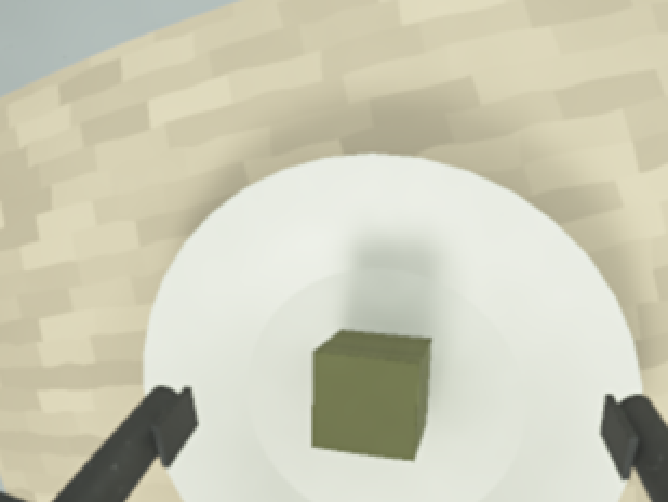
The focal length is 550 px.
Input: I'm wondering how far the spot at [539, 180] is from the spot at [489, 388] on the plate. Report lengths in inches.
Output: 4.1
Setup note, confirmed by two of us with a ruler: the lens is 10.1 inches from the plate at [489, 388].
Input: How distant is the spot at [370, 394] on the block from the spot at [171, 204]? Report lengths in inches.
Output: 6.1
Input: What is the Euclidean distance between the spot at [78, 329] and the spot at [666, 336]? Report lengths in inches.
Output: 13.3
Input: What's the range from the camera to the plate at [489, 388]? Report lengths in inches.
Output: 10.1
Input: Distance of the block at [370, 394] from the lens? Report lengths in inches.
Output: 8.9
